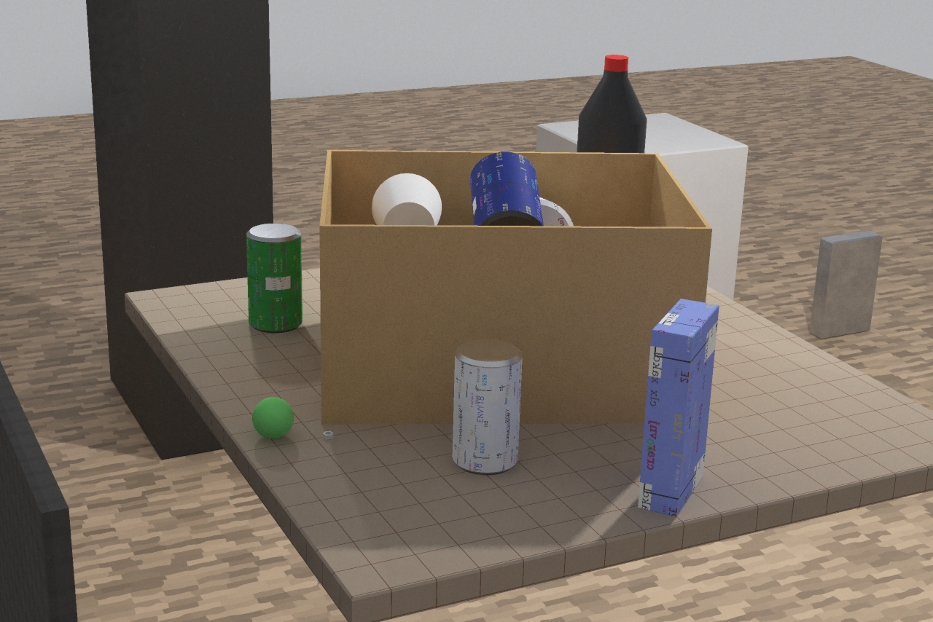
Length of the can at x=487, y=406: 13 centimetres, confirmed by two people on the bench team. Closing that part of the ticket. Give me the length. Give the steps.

True size ~ 13.0 cm (as stated)
So the length is 13.0 cm.
